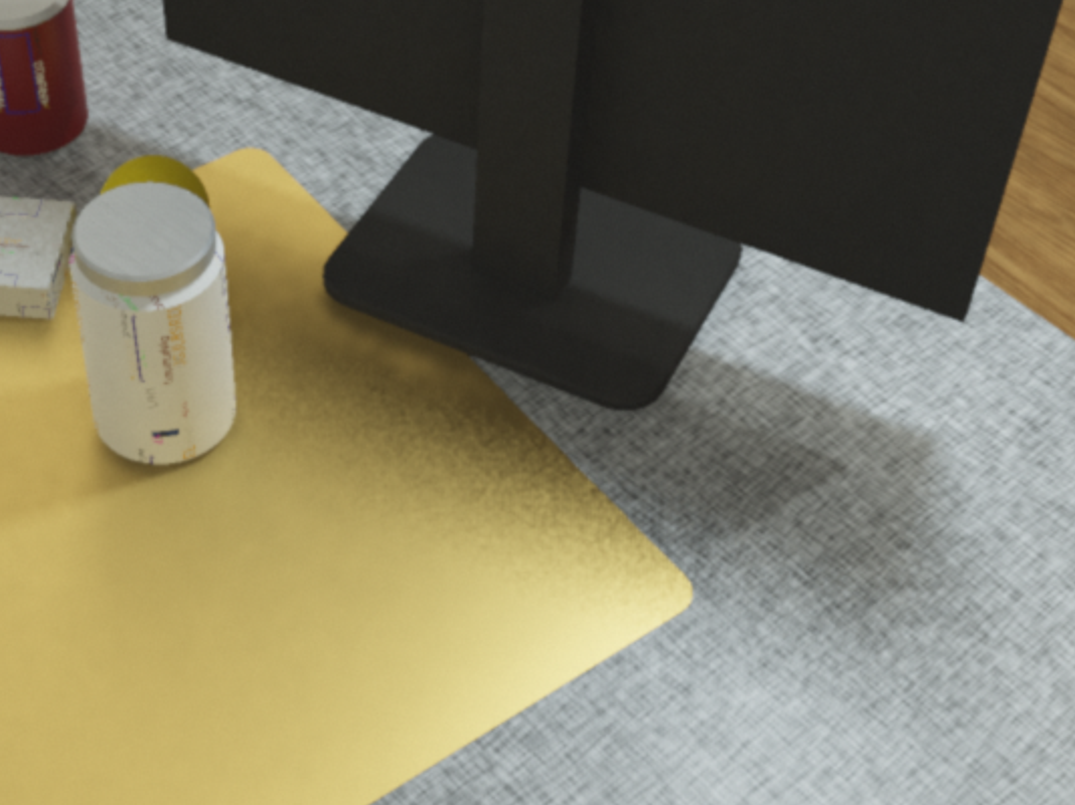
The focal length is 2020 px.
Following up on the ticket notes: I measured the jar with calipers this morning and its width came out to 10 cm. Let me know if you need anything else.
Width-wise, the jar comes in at 10 cm.
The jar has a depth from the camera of 133 cm.
